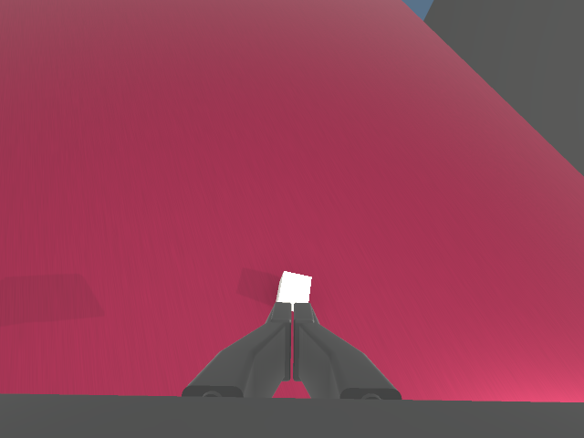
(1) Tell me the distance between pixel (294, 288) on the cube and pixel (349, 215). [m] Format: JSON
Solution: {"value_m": 0.103}
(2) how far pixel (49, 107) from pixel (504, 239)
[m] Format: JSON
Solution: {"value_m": 0.462}
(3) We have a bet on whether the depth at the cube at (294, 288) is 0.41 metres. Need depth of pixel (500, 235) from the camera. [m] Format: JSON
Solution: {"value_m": 0.317}
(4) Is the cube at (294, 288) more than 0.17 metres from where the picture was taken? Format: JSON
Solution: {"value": true}
